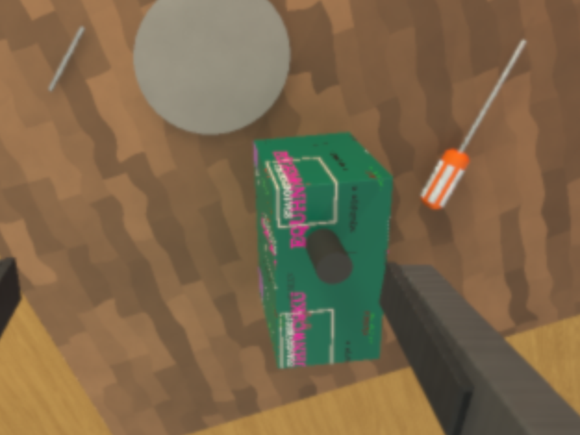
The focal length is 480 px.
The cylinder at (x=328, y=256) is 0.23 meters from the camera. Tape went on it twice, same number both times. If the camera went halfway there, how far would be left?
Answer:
0.115 meters
